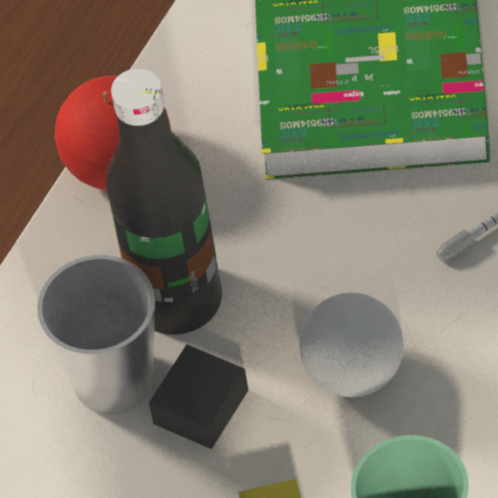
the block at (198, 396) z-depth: 222 cm
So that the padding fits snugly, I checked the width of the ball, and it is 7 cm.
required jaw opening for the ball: 7 cm
